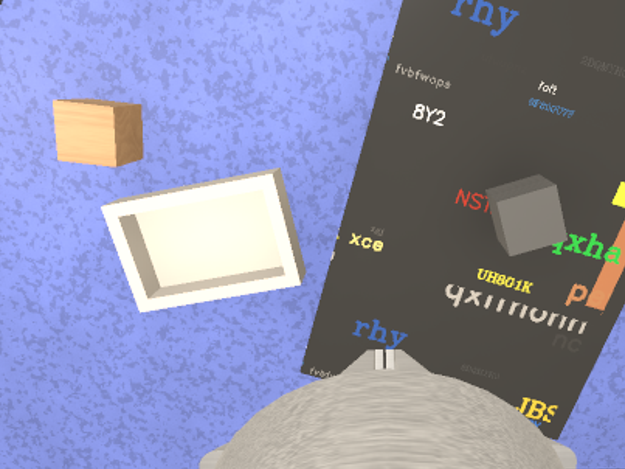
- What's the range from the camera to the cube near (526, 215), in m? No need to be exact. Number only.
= 0.23
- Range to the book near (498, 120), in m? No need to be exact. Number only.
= 0.25
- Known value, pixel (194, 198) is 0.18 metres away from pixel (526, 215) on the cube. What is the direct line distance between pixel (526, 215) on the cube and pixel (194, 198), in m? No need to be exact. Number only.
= 0.18
